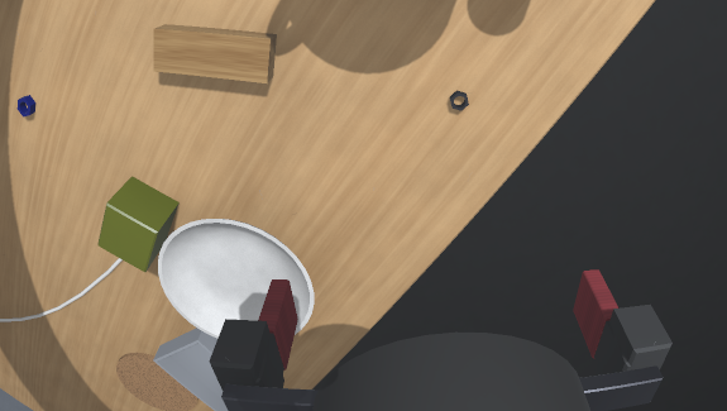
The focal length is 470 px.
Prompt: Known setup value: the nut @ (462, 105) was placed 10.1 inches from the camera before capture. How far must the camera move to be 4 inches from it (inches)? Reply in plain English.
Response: That comes to 6.1 inches.

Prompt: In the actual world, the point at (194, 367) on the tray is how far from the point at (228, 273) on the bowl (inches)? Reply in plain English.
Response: I get 4.9 inches.

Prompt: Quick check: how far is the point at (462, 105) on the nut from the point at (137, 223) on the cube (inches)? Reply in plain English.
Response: Straight line: 8.1 inches.

